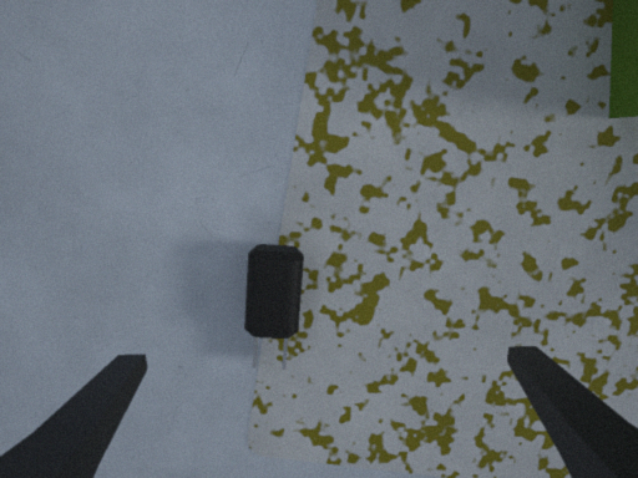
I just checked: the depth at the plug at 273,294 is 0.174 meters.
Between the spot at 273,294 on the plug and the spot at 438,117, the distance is 0.092 meters.
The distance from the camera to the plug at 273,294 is 0.174 meters.
